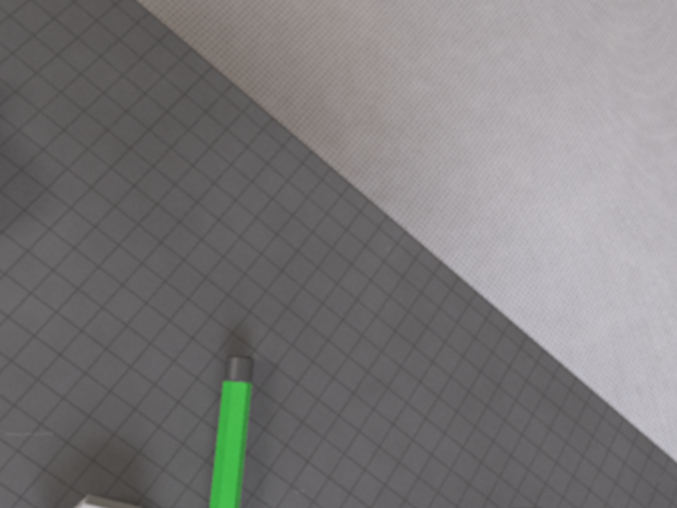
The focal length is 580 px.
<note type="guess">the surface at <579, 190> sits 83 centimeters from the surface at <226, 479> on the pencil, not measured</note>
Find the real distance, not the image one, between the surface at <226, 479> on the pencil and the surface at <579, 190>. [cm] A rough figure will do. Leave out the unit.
108

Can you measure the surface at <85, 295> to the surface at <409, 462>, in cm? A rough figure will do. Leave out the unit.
14

